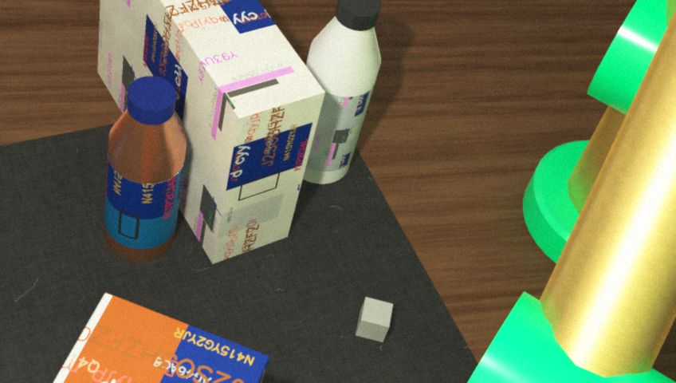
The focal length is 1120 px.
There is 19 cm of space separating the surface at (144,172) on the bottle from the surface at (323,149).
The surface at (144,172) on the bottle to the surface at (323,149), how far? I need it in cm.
19
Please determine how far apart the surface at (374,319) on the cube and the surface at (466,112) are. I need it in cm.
28.4
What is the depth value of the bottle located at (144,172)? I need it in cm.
82.2
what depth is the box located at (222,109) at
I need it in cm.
80.5
